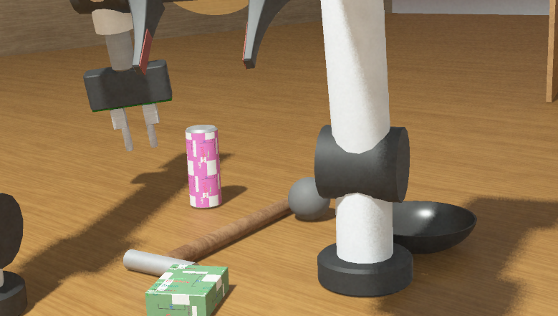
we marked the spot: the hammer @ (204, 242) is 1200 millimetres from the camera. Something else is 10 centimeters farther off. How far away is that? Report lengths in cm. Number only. 130
